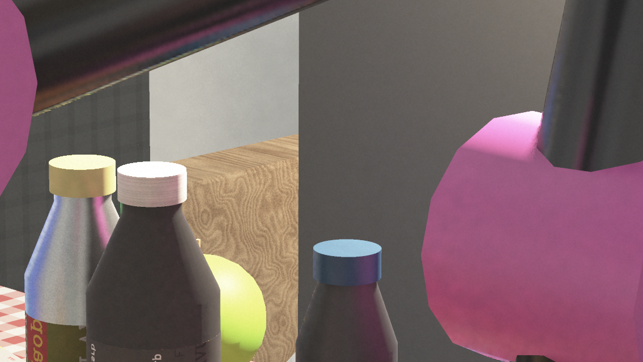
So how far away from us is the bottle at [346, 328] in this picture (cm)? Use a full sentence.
The depth of the bottle at [346, 328] is 118.6 centimeters.

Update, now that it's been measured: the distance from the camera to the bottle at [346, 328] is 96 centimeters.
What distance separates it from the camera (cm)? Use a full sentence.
The bottle at [346, 328] sits 96 centimeters from the camera.

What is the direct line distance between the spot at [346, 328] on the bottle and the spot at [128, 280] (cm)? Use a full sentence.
The distance from the spot at [346, 328] on the bottle to the spot at [128, 280] is 7.9 centimeters.

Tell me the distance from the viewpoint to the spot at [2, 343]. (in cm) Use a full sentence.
In camera coordinates, the spot at [2, 343] has a depth of 125.4 centimeters.

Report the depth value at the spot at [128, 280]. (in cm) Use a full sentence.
In camera coordinates, the spot at [128, 280] has a depth of 94.7 centimeters.

